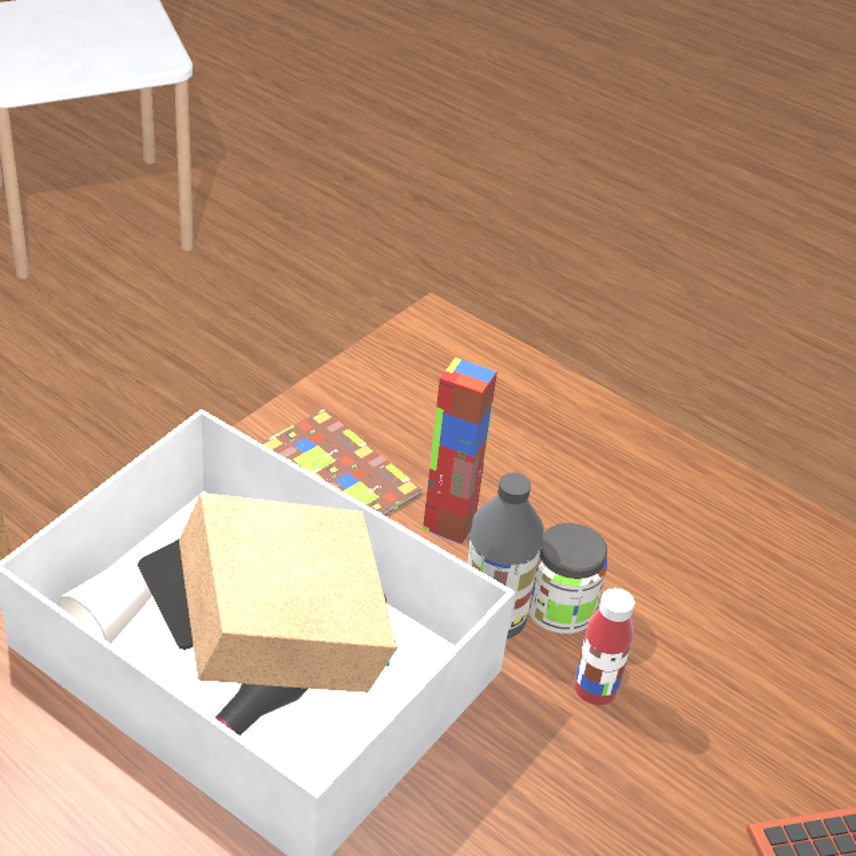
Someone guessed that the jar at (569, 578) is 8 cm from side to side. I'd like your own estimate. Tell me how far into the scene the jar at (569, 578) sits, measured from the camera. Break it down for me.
Real size ≈ 6.5 cm
Edge pixels: (537, 572), (602, 585)
Size in the image = √((602 - 537)² + (585 - 572)²) = 66 px
Focal length ≈ 1480 px
Distance = focal length × real size / size in the image = 1480 × 6.5 / 66 = 145.8 cm
